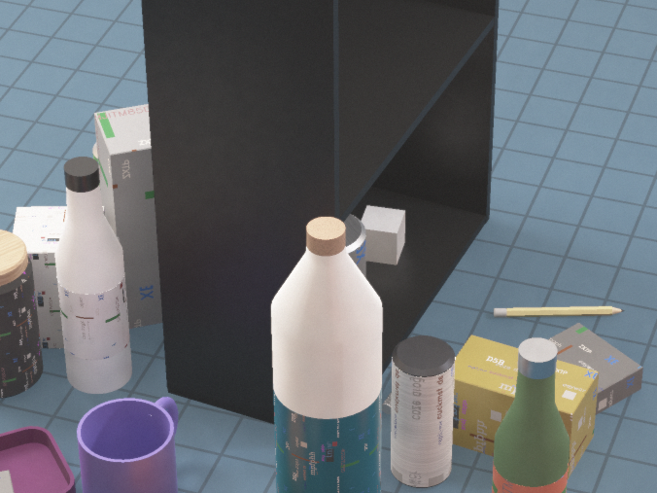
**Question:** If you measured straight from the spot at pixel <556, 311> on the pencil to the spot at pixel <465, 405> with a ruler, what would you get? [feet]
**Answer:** 0.7 ft

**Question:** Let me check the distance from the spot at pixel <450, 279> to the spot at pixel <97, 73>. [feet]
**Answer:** 1.7 ft

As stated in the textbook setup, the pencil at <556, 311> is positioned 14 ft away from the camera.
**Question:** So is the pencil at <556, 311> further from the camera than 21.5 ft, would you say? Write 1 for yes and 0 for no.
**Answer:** 0

